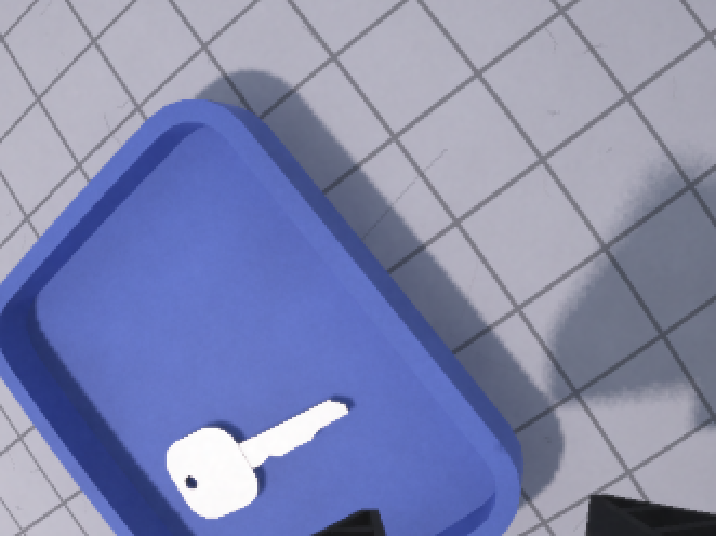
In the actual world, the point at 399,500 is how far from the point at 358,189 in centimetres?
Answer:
7.4
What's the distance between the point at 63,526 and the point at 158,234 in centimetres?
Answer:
9.8
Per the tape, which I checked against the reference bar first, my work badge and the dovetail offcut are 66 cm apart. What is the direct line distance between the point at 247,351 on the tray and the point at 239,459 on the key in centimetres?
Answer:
2.7
